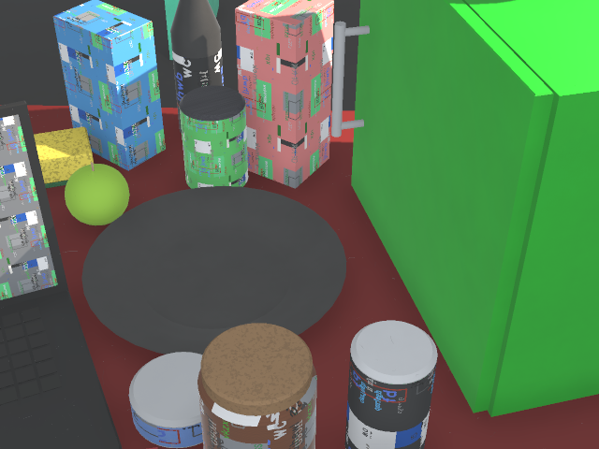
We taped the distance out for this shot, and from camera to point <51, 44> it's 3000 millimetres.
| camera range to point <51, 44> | 3000 millimetres |
